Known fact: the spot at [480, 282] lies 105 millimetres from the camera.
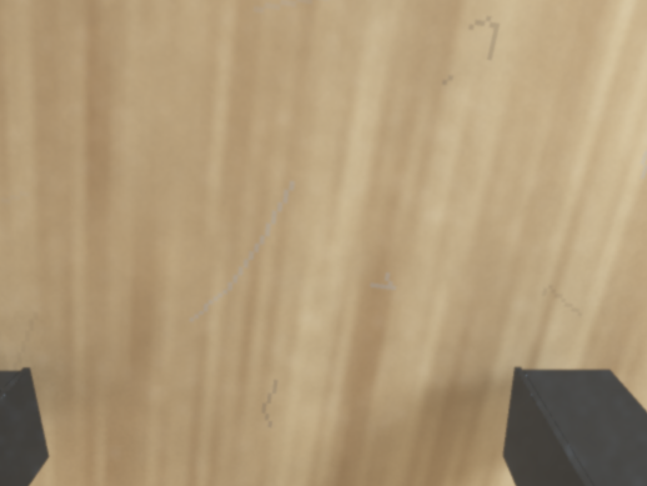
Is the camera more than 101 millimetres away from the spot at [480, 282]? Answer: Yes
